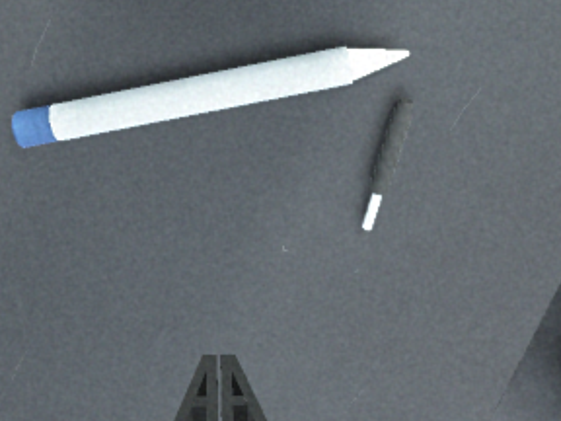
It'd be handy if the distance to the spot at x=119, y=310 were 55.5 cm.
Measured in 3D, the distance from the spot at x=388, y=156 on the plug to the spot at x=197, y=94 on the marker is 7.7 cm.
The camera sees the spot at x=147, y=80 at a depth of 24.6 cm.
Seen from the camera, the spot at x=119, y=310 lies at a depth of 30.6 cm.
